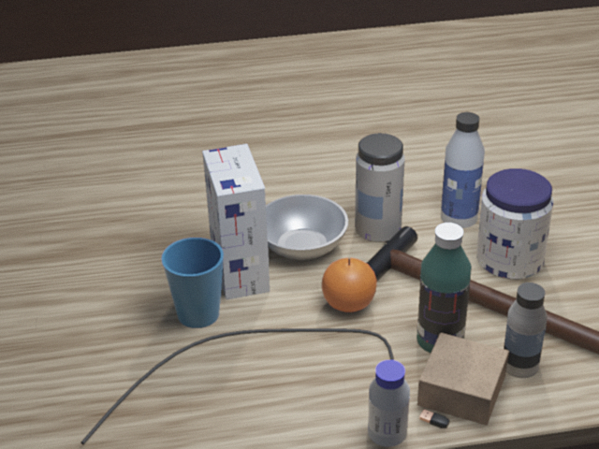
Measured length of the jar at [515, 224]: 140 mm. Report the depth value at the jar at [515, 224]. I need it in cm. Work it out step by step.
Actual size ≈ 14.0 cm, as given
Edges: (506, 277), (522, 168)
Size in pixels = √((522 − 506)² + (277 − 168)²) = 110 px
Focal length ≈ 1040 px
Depth = focal length × actual size / size in pixels = 1040 × 14.0 / 110 = 132.4 cm
